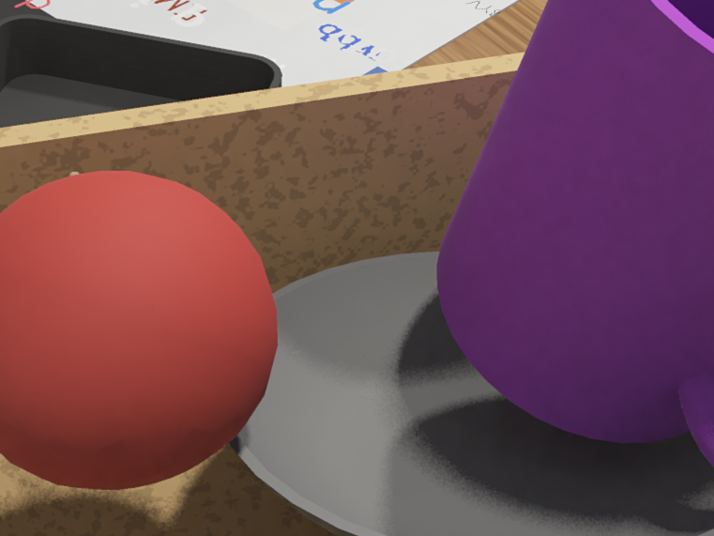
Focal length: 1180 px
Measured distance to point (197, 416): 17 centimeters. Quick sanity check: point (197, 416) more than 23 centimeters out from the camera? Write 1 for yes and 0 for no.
0
